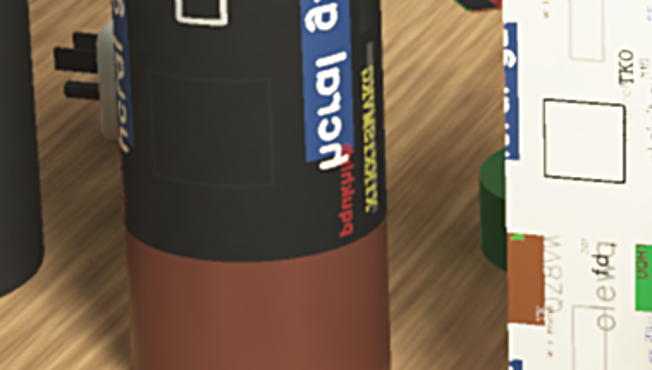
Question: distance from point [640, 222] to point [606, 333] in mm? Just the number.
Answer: 26

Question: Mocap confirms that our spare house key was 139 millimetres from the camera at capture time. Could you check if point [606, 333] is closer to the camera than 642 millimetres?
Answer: No.

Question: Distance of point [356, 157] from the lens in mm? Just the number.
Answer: 830

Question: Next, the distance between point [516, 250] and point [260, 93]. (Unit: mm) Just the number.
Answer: 76

